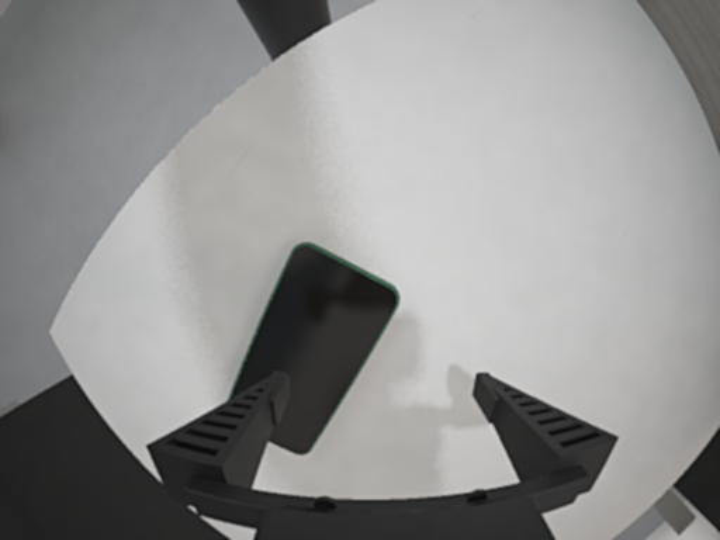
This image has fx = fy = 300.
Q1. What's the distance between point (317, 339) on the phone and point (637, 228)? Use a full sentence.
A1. A straight line from point (317, 339) on the phone to point (637, 228) would be 25.9 centimetres long.

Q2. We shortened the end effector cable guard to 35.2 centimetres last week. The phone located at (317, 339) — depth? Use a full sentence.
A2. The distance between the lens and the phone located at (317, 339) is 17.4 centimetres.

